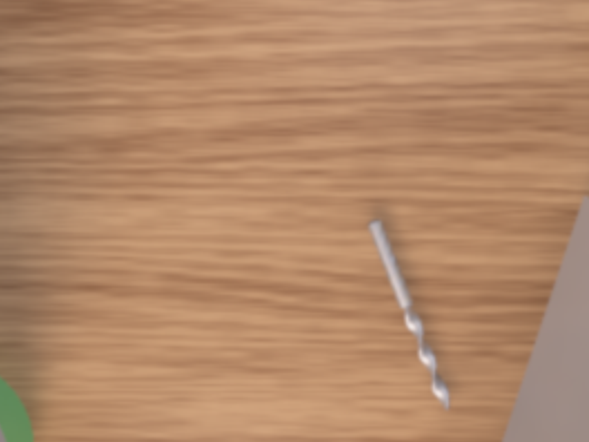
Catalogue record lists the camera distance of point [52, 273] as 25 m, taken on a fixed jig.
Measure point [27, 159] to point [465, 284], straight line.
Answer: Around 16.3 centimetres.
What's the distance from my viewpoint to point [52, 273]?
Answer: Roughly 24.9 centimetres. The 25 m figure must have the wrong number or unit.
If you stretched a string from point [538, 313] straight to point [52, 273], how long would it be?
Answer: 17.8 centimetres or so.
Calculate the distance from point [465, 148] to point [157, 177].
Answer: Looks like 11 centimetres.
